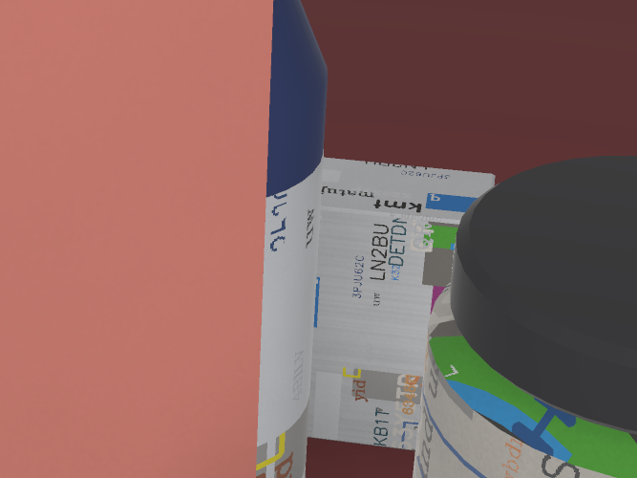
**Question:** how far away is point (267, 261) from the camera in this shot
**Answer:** 32.9 centimeters

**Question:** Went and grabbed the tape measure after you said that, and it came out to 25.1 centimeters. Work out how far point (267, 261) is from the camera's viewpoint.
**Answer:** 25.1 centimeters

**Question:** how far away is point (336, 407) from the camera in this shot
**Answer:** 32.2 centimeters

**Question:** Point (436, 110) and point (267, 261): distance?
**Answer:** 22.7 centimeters

